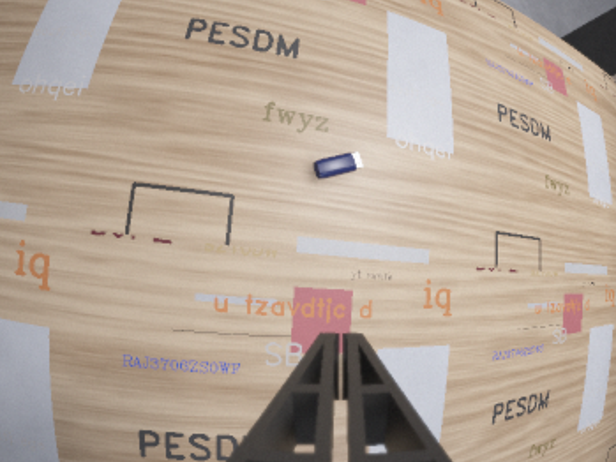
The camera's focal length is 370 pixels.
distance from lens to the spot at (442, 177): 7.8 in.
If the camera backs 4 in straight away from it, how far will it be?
11.8 in.
